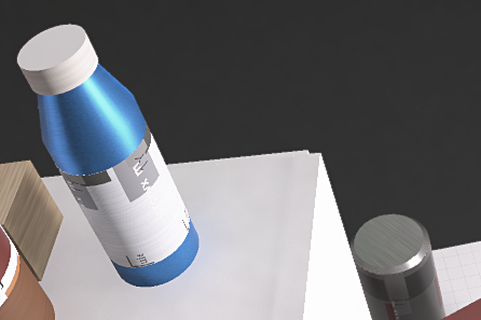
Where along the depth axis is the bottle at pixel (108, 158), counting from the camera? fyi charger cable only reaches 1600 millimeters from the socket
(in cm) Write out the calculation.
True size: about 4.2 cm
Opposite edges: (63, 177), (151, 133)
Size in pixels = sqrt((151 - 63)^2 + (177 - 133)^2) = 98 px
Focal length: about 870 px
Distance from the camera = focal length * true size / size in pixels = 870 * 4.2 / 98 = 37.3 cm
